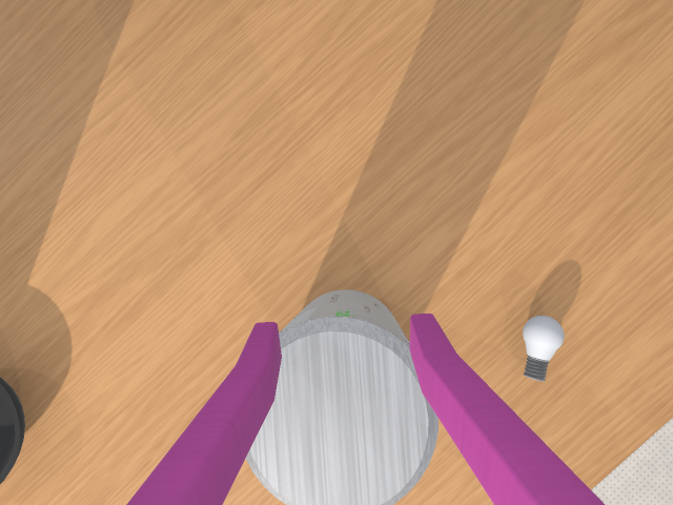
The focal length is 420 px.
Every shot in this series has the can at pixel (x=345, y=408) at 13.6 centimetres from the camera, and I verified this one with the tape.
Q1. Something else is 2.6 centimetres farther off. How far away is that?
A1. 16.2 centimetres

